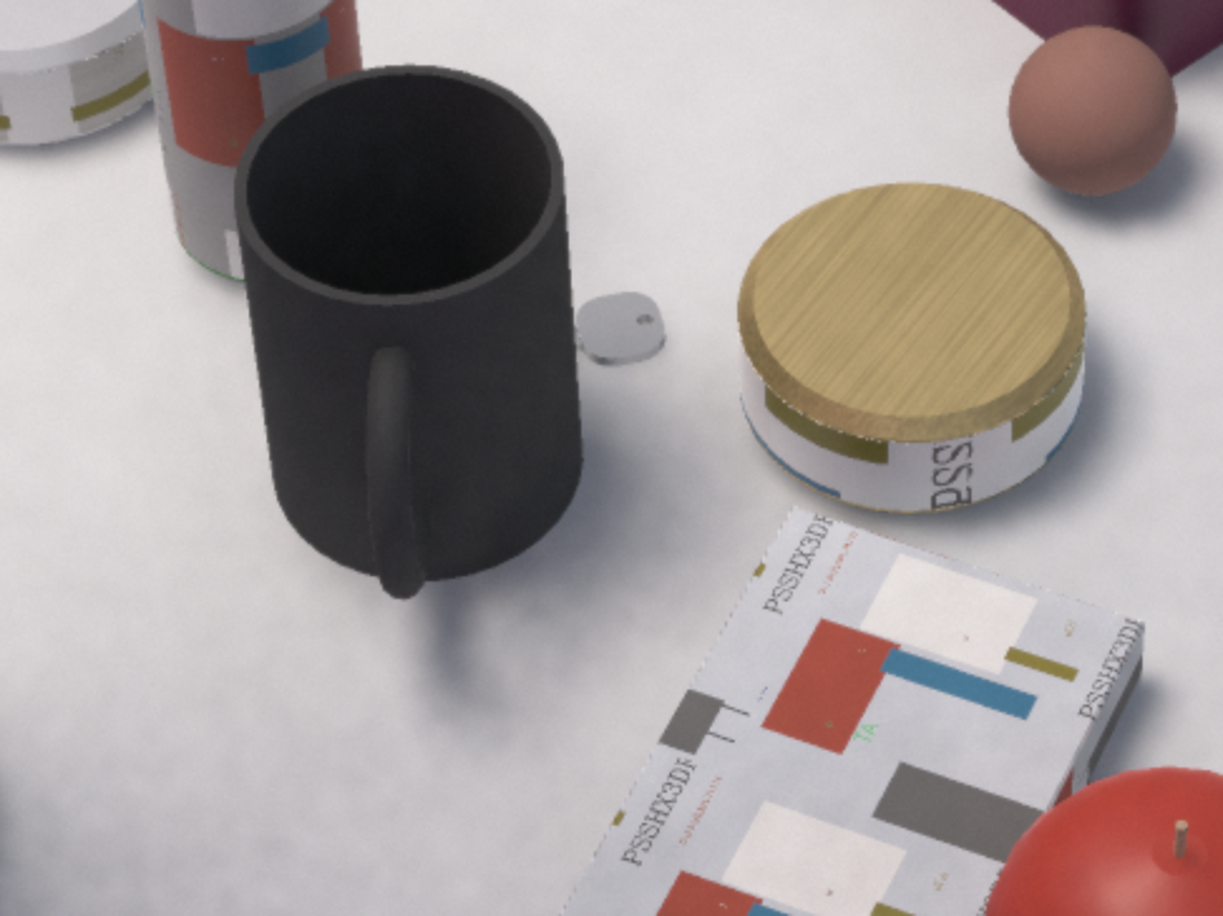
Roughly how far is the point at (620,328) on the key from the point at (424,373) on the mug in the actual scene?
around 115 millimeters

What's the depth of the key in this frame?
around 1250 millimeters

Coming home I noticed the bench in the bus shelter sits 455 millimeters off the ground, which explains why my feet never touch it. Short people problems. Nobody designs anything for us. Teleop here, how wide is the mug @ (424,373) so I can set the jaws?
around 75 millimeters

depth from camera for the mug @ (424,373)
around 1147 millimeters

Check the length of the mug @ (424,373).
around 125 millimeters

